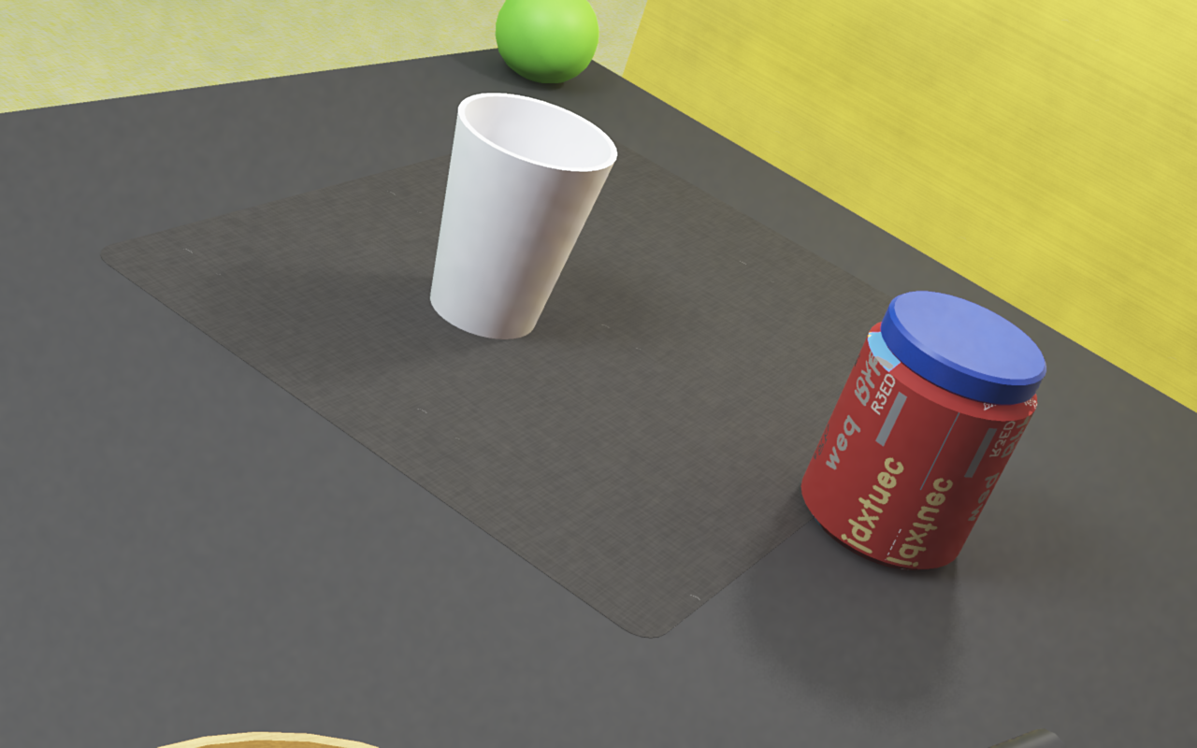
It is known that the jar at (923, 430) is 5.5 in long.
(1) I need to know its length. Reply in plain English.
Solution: 5.5 in, as you mentioned.
